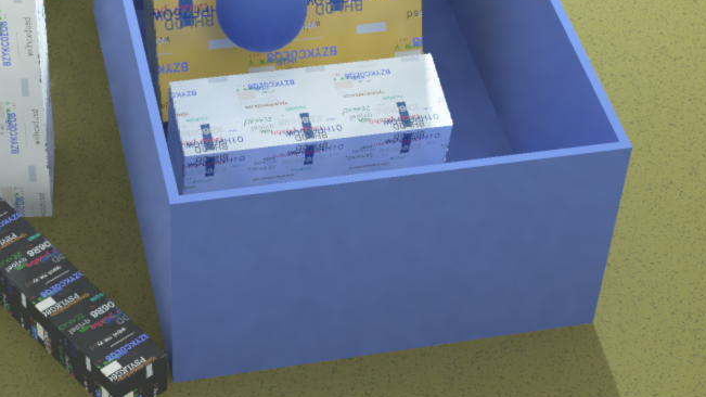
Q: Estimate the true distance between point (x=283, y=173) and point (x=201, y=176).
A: 6.1cm
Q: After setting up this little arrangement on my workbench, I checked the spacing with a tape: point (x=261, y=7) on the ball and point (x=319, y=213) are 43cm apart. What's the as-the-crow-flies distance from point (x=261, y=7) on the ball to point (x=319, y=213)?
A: 43cm
